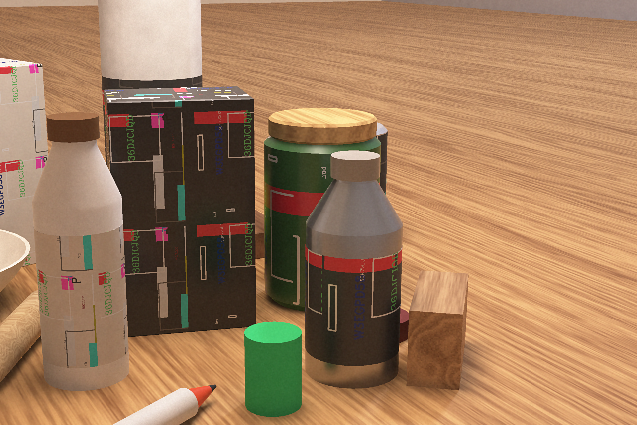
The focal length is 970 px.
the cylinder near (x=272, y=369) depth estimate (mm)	551
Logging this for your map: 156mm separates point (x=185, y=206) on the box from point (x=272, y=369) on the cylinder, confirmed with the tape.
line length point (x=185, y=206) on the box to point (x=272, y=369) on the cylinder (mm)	156
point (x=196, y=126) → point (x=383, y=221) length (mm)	151
